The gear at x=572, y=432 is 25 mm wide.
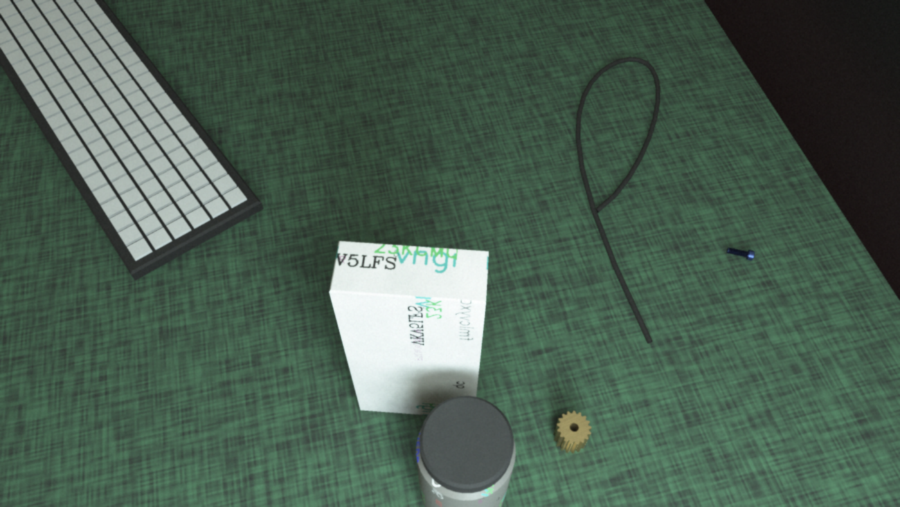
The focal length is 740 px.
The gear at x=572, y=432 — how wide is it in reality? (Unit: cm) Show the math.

Actual size ≈ 2.5 cm (as stated)
So the width is 2.5 cm.
